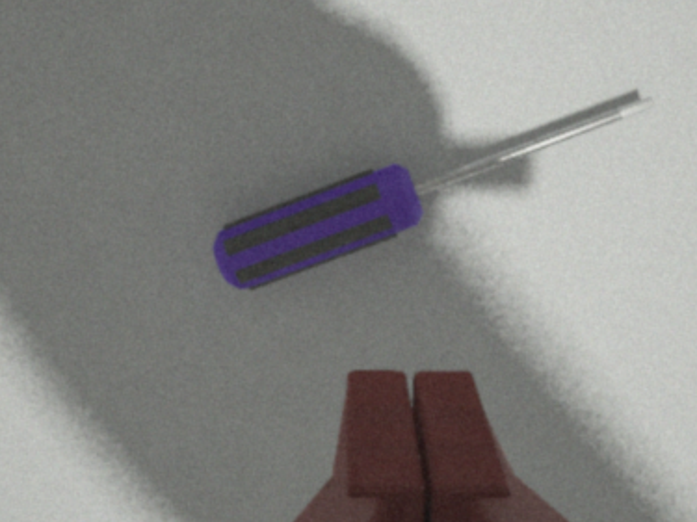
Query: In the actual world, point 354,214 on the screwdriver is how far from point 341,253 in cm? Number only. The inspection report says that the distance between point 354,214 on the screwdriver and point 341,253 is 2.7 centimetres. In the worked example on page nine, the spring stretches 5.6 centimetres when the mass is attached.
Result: 2.7
